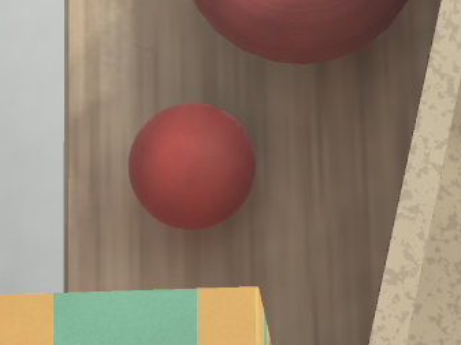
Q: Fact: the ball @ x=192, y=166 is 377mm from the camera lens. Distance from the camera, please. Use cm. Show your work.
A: Distance ≈ 37.7 cm (as stated)
So the depth is 37.7 cm.
